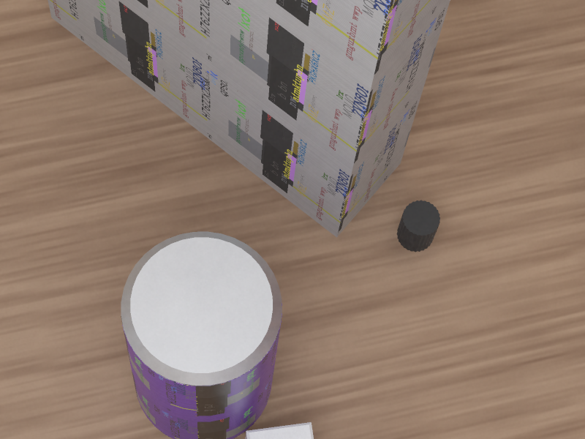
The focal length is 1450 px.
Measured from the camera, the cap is 71.4 cm away.
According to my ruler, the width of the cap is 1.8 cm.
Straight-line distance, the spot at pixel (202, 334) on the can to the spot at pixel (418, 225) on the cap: 16.8 cm.
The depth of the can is 59.1 cm.
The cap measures 1.8 cm across.
